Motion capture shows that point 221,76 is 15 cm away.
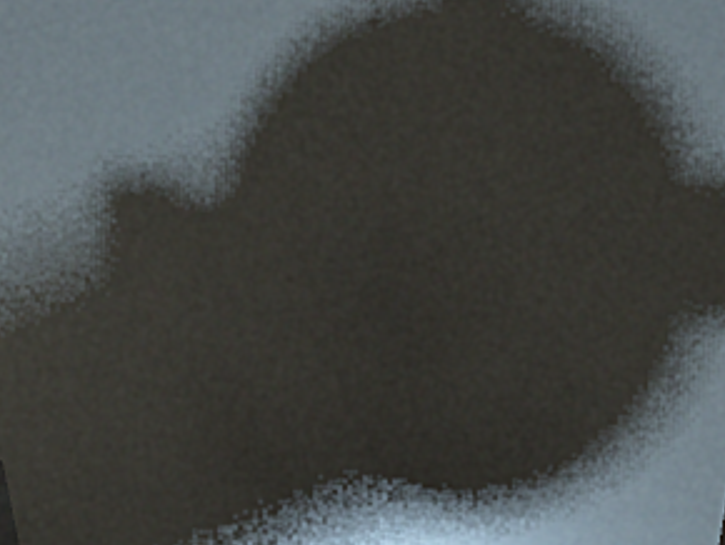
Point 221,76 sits 15 cm from the camera.
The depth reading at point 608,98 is 14.8 cm.
